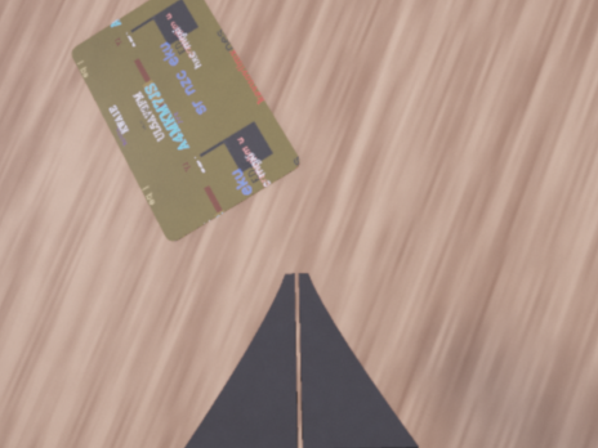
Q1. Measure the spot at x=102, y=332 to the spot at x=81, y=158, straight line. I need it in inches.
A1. Roughly 2.5 inches

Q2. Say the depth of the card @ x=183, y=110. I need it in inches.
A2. Roughly 7.2 inches

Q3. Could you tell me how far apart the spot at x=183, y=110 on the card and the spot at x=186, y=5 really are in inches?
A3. Roughly 1.6 inches

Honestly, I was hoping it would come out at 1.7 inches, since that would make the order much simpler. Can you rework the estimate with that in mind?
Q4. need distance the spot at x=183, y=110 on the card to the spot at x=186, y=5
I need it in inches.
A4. Roughly 1.6 inches

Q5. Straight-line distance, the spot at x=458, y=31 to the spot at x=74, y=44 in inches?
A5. Roughly 5.6 inches

